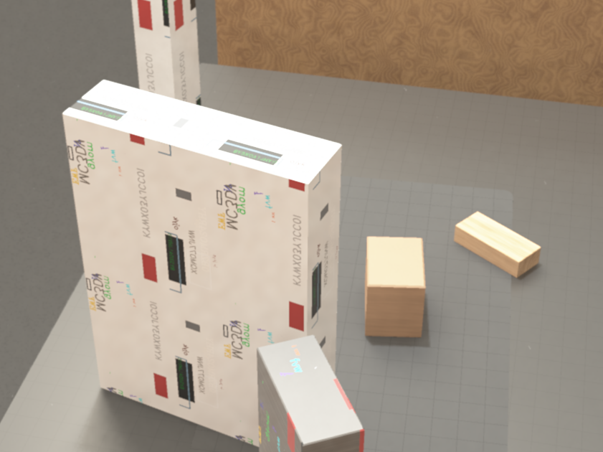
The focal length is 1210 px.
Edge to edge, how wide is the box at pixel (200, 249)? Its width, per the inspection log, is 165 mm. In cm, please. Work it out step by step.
Real size = 16.5 cm (from the question)
Answer: 16.5 cm
